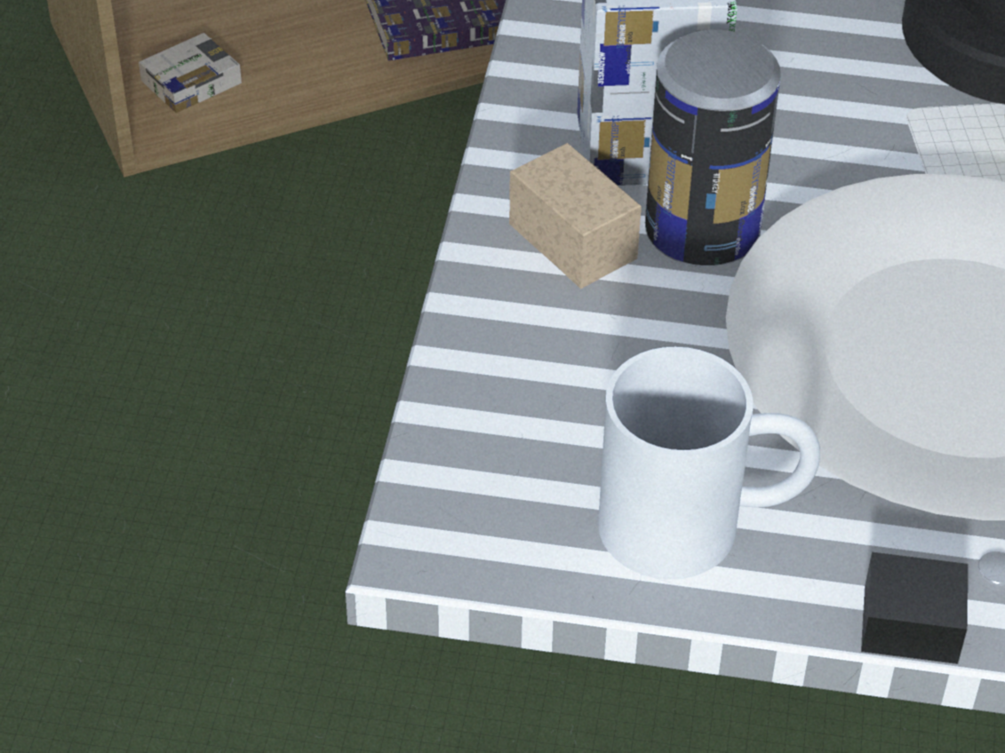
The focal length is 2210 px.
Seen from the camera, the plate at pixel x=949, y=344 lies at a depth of 119.8 cm.
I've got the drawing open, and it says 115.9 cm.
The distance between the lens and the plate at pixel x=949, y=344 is 115.9 cm.
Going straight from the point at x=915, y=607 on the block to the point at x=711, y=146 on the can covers 26.9 cm.
